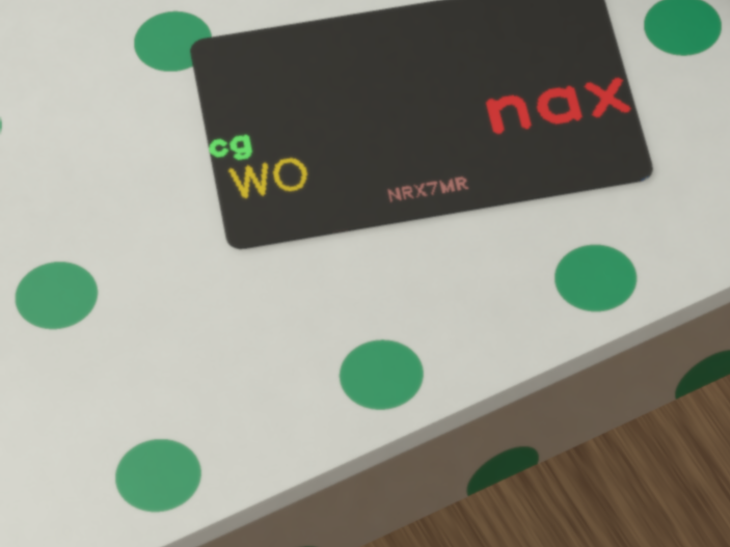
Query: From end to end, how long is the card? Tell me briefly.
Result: About 86 millimeters.
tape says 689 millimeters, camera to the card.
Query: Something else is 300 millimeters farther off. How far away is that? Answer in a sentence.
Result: Going by the figure you gave, it's 989 millimeters.
